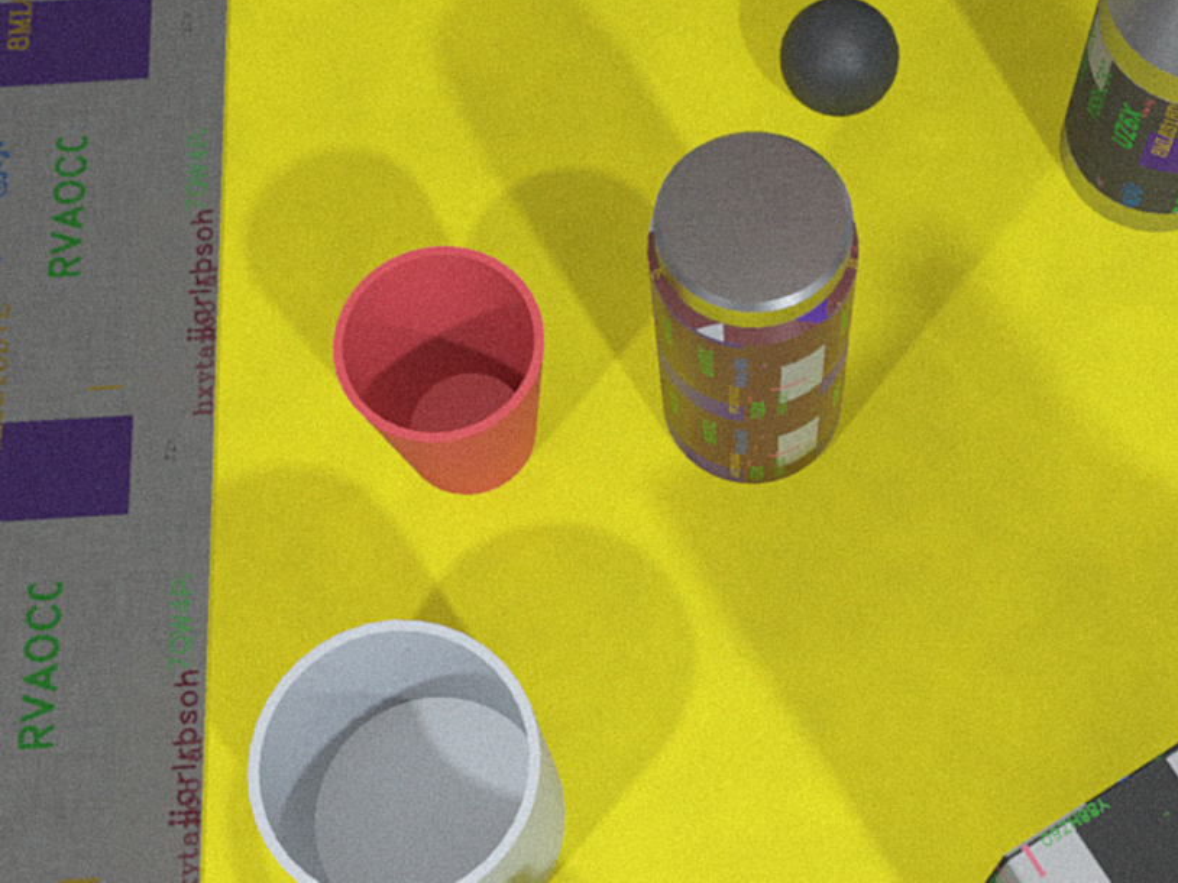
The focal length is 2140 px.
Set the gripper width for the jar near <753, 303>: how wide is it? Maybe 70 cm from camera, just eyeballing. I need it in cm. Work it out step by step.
Distance from the camera ≈ 61.9 cm
Endpoints: (653, 307), (851, 307)
Span in the image = 851 - 653 = 198 px
Real span = distance from the camera * span in the image / focal length = 61.9 * 198 / 2140 = 5.7 cm
